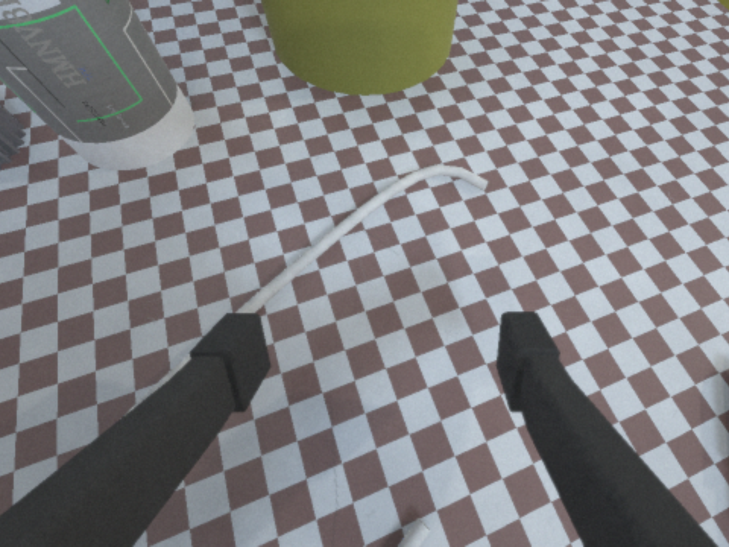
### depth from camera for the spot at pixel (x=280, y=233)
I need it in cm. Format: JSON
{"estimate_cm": 14.7}

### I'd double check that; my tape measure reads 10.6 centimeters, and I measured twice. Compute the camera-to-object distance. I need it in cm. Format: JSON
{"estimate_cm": 10.6}

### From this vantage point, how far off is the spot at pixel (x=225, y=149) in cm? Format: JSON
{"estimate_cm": 12.1}

